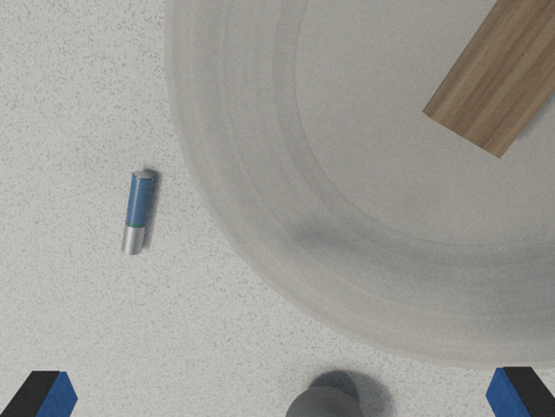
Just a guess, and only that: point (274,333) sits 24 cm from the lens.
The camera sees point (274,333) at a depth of 21.3 cm.
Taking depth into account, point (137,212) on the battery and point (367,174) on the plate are 11.4 cm apart.
